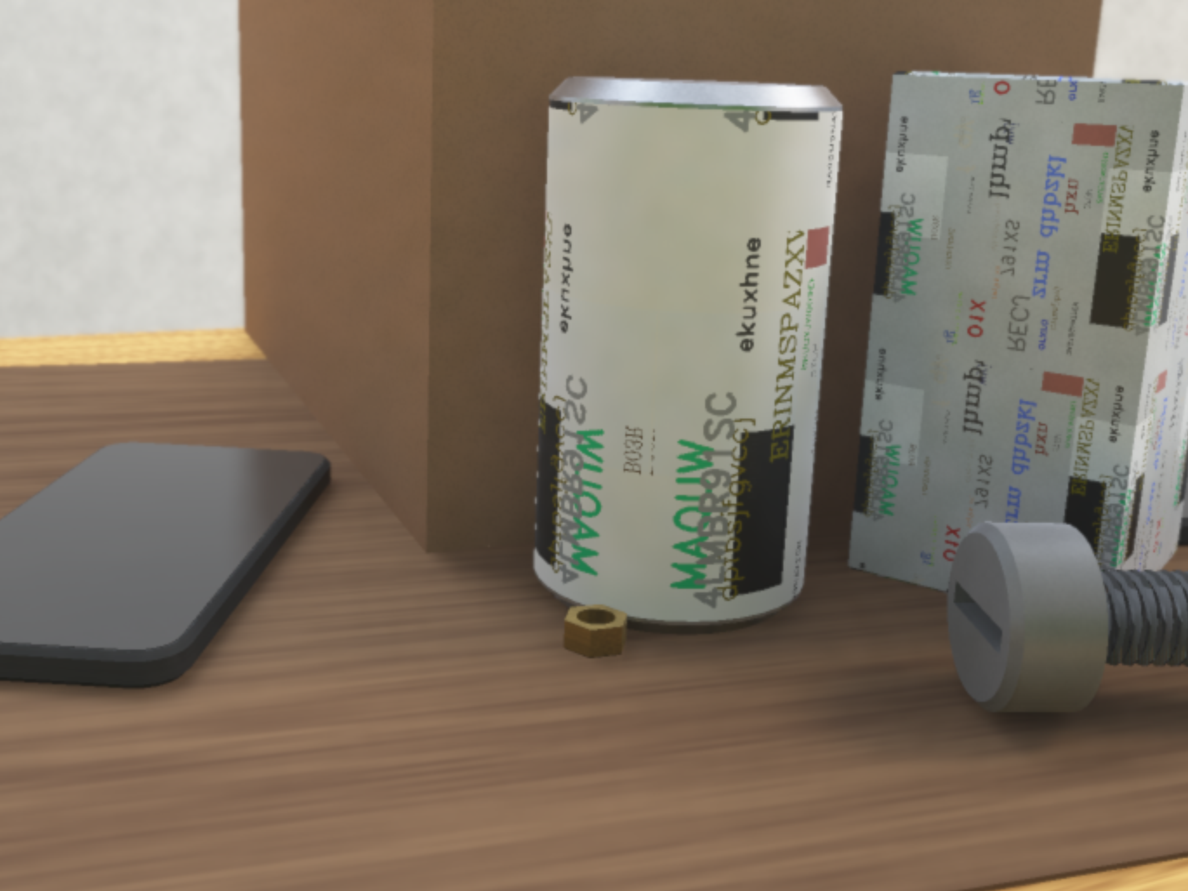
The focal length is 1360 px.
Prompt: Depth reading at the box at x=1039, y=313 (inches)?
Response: 12.3

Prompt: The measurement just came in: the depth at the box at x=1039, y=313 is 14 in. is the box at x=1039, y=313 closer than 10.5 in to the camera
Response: Nope.

